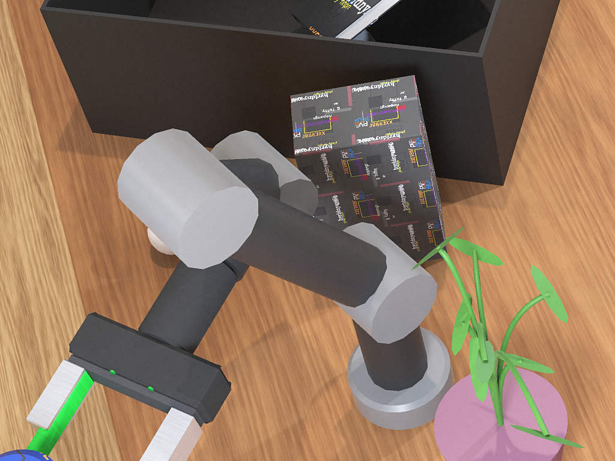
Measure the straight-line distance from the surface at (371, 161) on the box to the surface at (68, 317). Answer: 139 cm
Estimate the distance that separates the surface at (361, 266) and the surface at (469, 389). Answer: 14 cm
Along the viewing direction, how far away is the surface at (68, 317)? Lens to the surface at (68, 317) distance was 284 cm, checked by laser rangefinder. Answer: 284 cm
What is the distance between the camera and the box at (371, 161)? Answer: 152 cm
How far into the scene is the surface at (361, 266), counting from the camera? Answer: 138 cm
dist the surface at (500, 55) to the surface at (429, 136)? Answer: 10 cm
